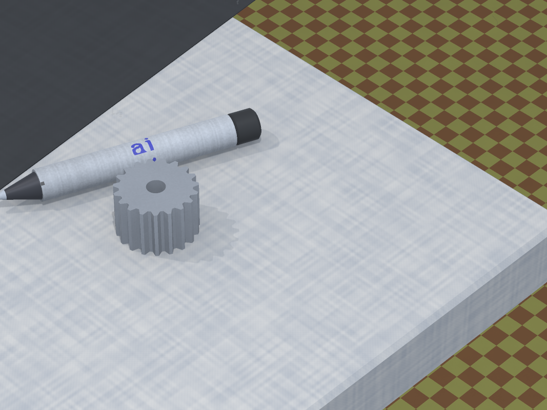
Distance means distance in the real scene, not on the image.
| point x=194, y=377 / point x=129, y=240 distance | 6.8 centimetres |
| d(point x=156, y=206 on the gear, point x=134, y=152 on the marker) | 4.1 centimetres |
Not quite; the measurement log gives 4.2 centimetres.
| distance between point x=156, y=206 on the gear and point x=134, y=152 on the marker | 4.2 centimetres |
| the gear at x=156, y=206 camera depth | 76.5 centimetres |
